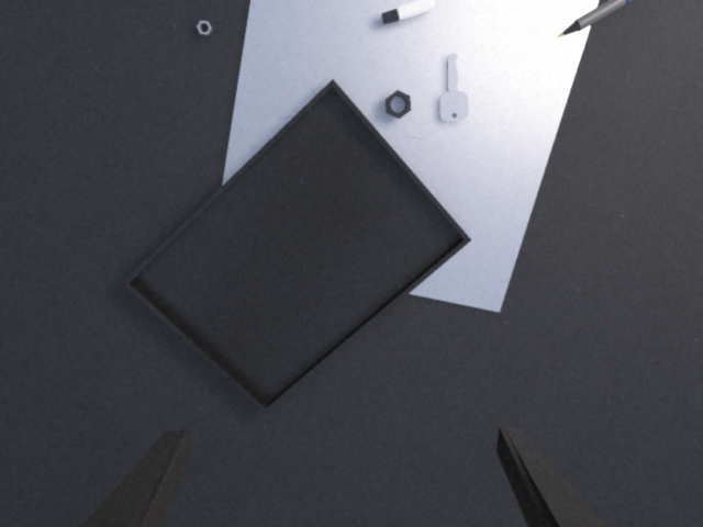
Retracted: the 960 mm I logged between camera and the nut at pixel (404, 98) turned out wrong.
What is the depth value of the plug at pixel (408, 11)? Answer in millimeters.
384 mm
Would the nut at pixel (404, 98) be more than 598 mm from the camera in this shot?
no
